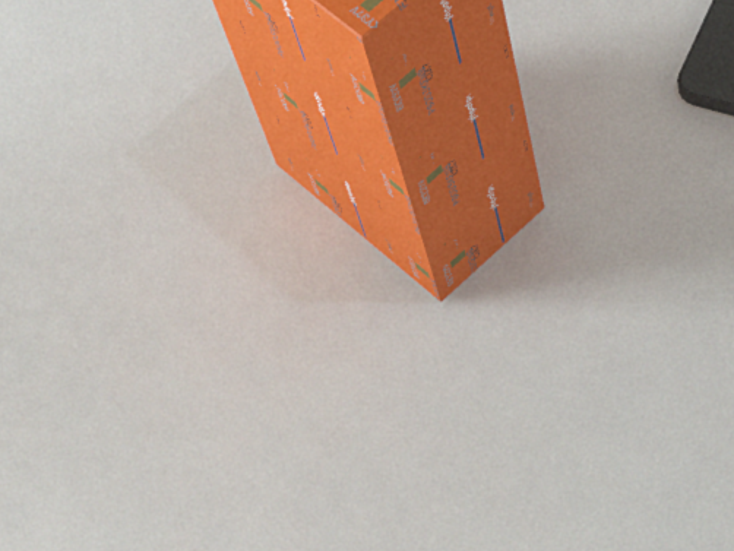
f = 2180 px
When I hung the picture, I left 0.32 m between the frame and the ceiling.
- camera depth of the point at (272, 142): 0.945 m
